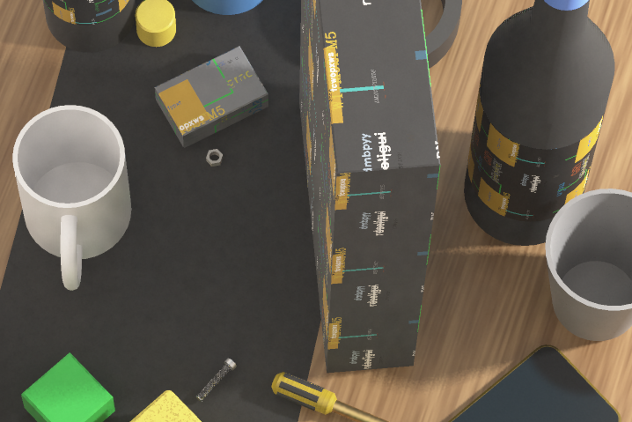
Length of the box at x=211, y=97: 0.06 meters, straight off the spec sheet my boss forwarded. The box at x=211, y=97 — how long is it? 0.06 meters
